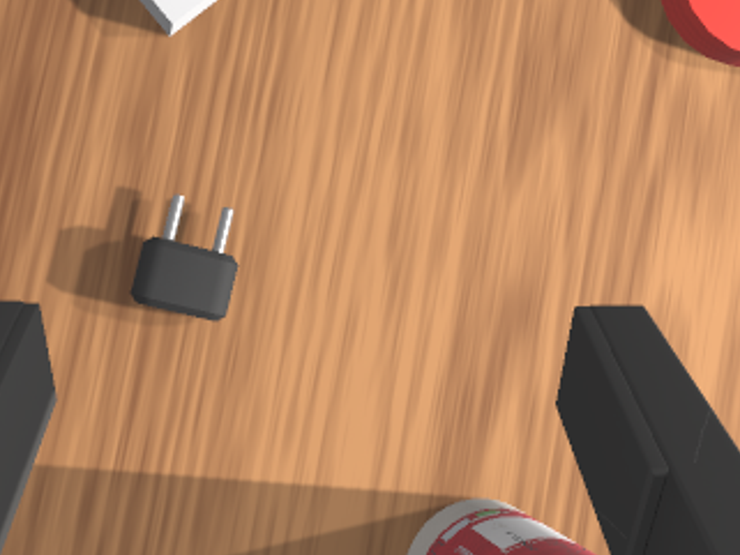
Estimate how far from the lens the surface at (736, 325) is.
Approx. 39.1cm.
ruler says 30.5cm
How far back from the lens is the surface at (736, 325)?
30.5cm.
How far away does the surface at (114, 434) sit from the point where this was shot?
Approx. 24.6cm.
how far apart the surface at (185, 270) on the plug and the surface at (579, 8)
Approx. 15.7cm.
